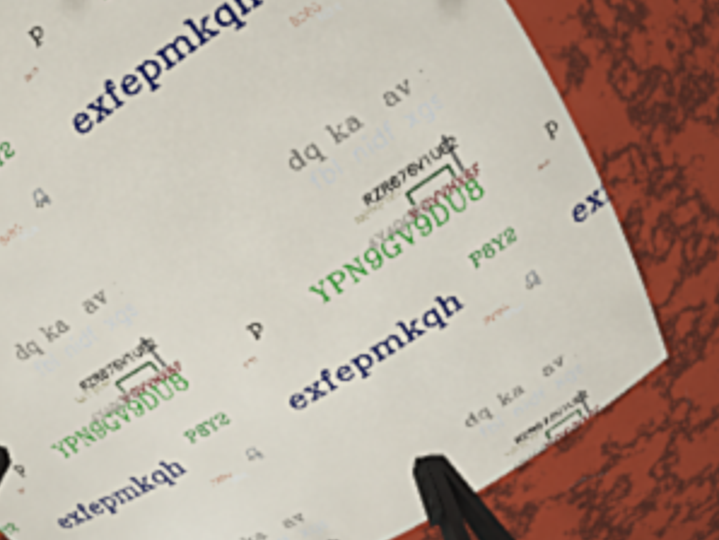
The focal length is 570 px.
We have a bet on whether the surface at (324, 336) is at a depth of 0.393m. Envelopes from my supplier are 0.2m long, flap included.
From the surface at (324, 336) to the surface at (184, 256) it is 0.039m.
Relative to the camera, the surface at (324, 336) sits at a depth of 0.141m.
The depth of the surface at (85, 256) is 0.125m.
